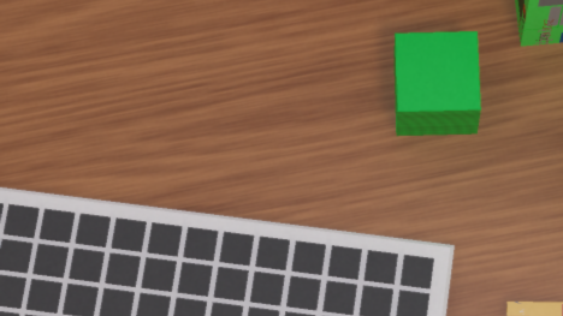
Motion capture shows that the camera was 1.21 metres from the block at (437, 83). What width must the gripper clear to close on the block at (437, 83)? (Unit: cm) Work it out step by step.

Distance = 121.0 cm (from the question)
Edge pixels: (395, 84), (479, 82)
Apparent span = √((479 - 395)² + (84 - 82)²) = 84 px
Focal length ≈ 2310 px
Physical span = distance · apparent span / focal length = 121.0 · 84 / 2310 = 4.4 cm
